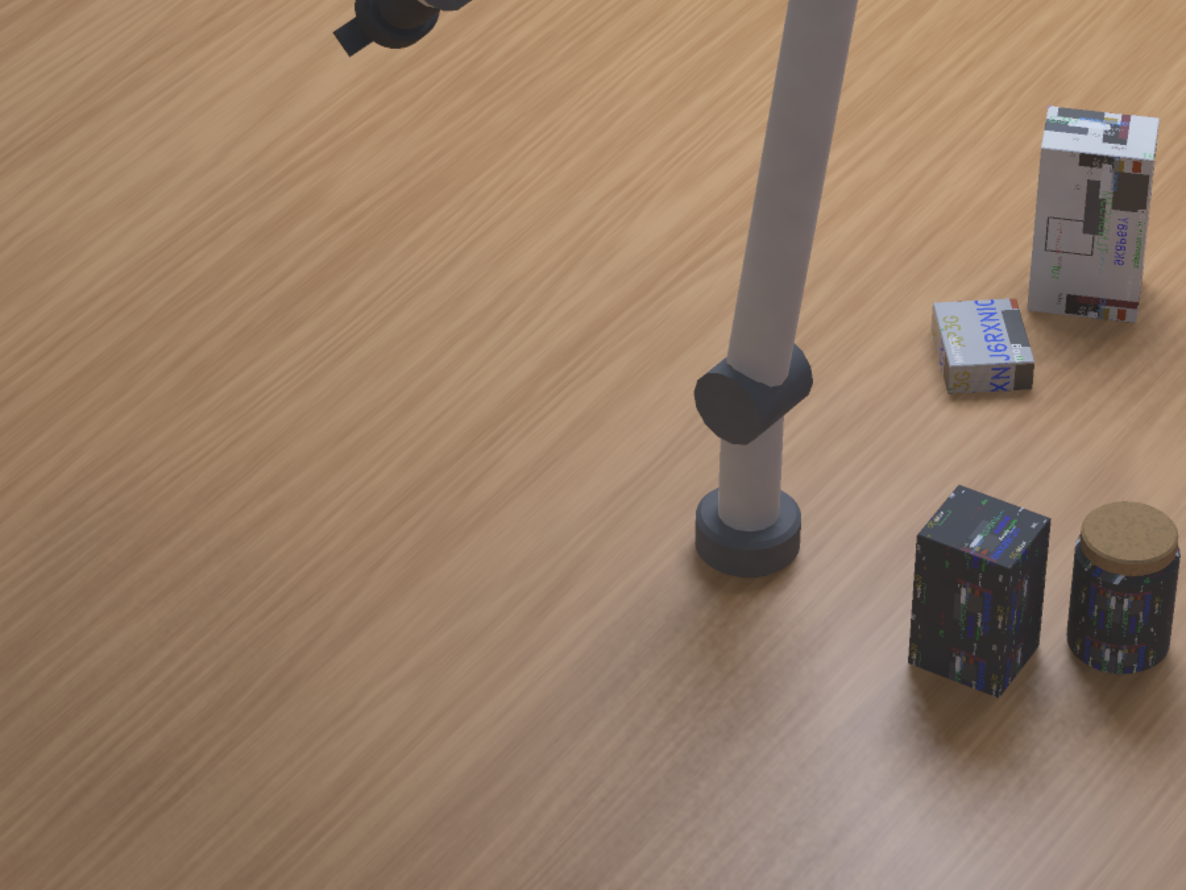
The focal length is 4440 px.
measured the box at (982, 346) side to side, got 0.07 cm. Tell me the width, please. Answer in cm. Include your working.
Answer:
0.07 cm can't be right, so I'll go by the picture.
Depth: about 355.0 cm
Opposite edges: (935, 348), (1027, 343)
Span in pixels = sqrt((1027 - 935)^2 + (348 - 343)^2) = 92 px
Physical span = depth * span in pixels / focal length = 355.0 * 92 / 4440 = 7.4 cm
